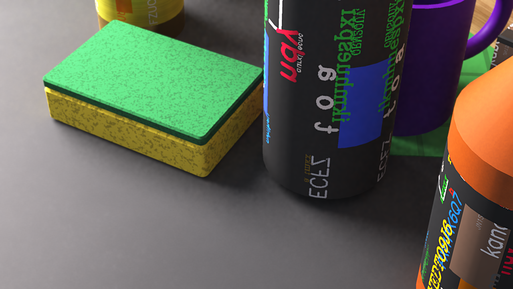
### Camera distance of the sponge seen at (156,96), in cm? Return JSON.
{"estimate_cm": 41.8}

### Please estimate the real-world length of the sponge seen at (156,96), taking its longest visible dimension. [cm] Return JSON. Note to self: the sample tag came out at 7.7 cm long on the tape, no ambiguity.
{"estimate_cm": 10.4}

